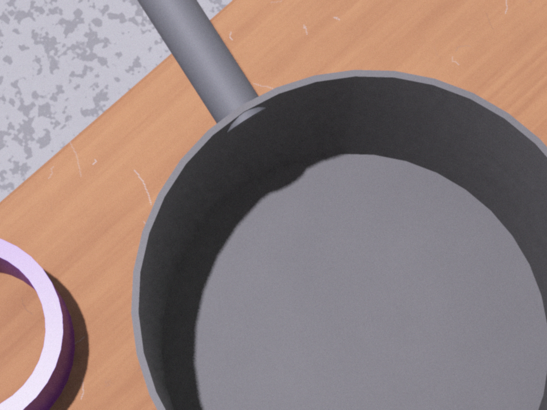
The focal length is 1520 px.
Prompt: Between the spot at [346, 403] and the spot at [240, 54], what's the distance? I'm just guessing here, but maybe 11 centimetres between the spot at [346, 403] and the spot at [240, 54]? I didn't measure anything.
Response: approx. 18.6 centimetres

